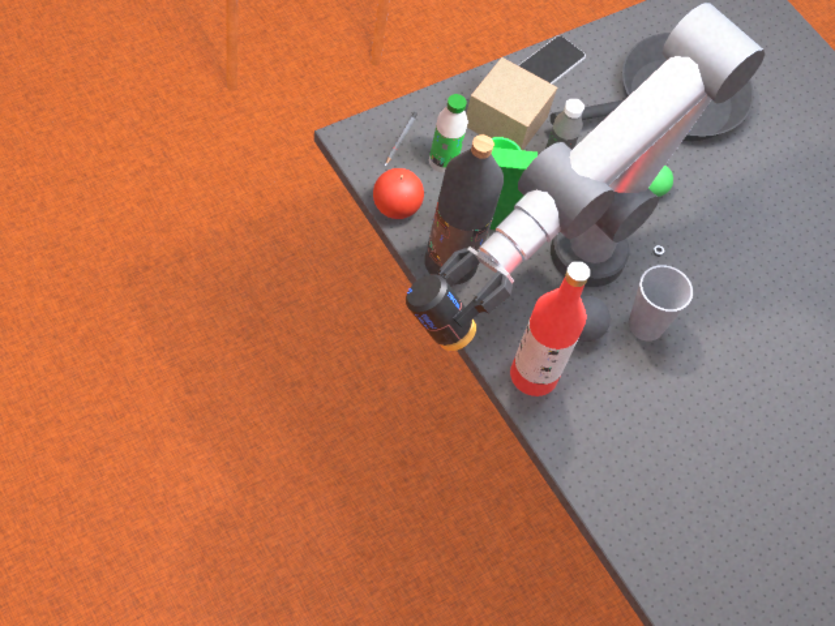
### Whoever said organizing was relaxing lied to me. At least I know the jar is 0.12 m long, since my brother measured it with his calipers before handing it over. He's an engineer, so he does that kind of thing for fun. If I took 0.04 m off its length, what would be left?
That would be 0.08 m.

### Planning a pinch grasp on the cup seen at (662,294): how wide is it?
0.12 m wide.

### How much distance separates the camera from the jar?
The depth is 1.81 m.

